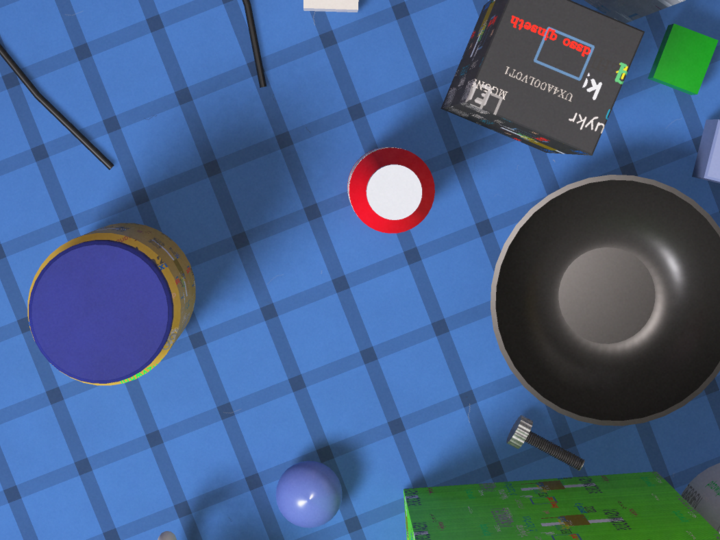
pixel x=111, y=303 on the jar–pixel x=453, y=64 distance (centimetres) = 27.5
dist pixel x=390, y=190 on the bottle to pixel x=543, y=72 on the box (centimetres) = 12.7
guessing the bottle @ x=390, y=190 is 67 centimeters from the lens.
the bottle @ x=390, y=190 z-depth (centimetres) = 104.6
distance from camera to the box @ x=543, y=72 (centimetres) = 95.9
